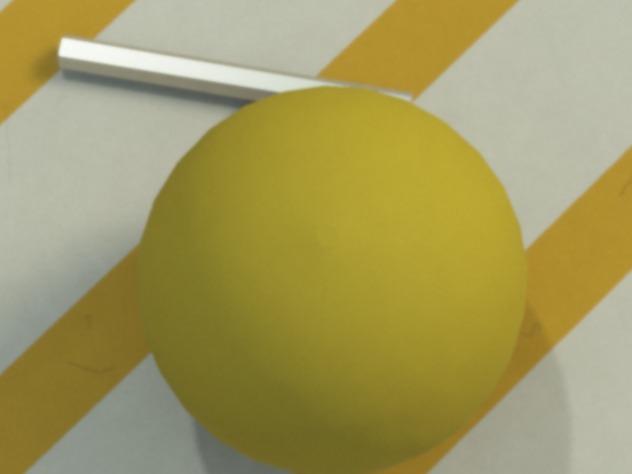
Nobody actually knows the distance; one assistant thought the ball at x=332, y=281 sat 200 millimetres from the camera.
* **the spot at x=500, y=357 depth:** 295 millimetres
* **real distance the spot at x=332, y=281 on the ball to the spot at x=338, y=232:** 5 millimetres
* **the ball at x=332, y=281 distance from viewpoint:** 281 millimetres
